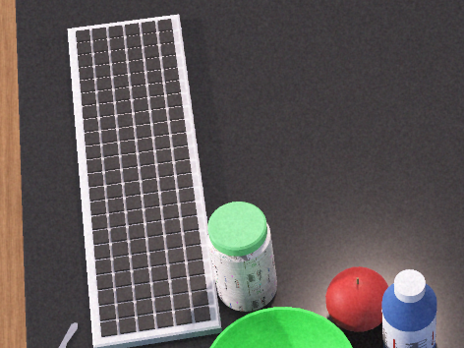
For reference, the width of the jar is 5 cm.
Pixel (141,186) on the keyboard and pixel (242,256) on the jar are 18 cm apart.
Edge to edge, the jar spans 5 cm.
